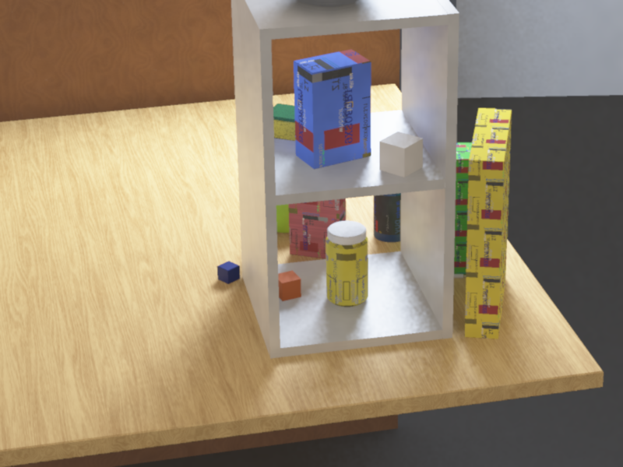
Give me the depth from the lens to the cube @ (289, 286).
9.4 feet
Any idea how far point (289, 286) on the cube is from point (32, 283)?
1.5 feet
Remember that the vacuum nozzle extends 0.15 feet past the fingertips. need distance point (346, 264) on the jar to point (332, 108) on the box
0.9 feet
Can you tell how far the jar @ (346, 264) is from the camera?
9.2 feet
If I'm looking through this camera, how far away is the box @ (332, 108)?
8.8 feet
